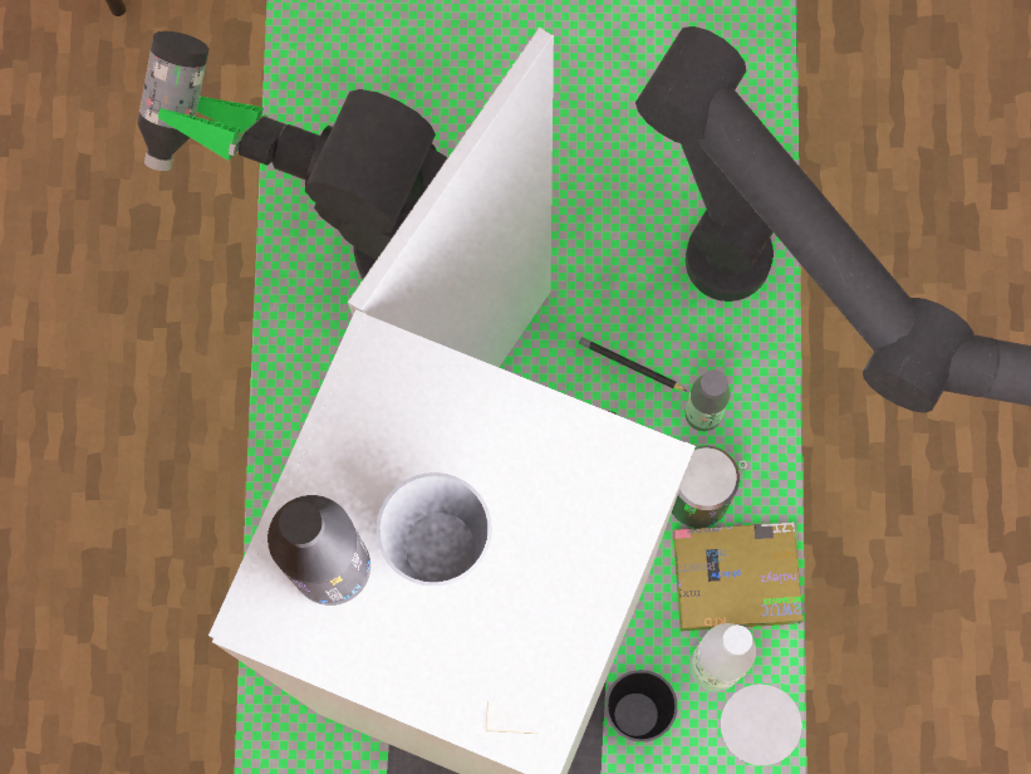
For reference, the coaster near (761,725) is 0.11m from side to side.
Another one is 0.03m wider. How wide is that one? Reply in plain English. That comes to 0.14m.
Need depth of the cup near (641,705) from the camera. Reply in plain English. 2.42m from the camera.
